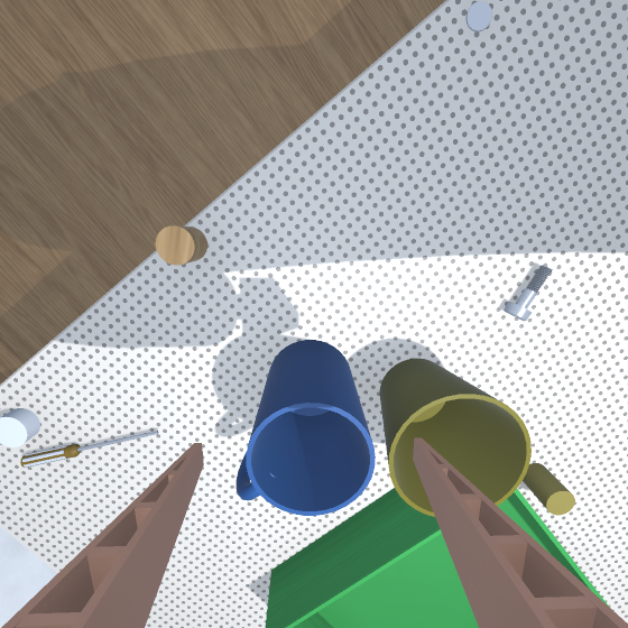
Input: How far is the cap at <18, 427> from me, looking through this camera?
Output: 11.8 in.
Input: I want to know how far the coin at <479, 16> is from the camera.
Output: 9.6 in.
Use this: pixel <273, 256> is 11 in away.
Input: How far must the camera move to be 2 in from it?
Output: 9 in.
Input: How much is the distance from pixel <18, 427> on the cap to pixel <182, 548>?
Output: 7.5 in.
